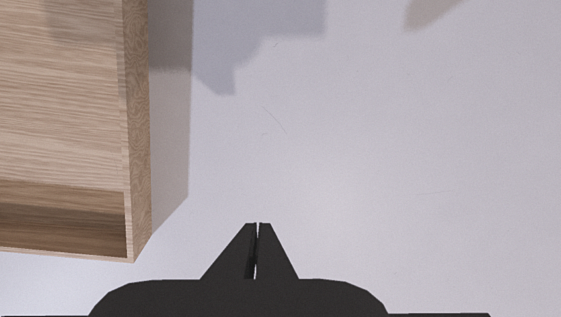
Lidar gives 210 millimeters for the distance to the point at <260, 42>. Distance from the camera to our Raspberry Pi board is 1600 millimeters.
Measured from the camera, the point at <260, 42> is 210 millimeters away.
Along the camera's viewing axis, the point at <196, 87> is 220 millimeters out.
